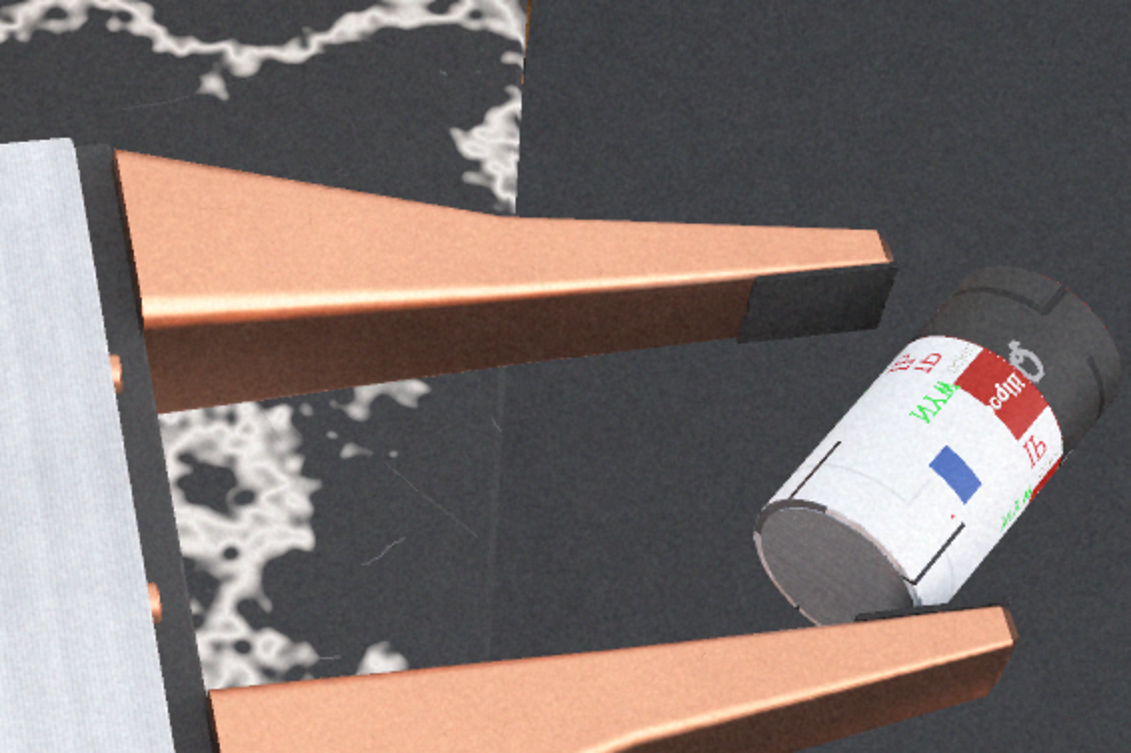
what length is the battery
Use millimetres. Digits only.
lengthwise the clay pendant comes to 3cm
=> 55
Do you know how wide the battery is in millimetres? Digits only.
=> 25
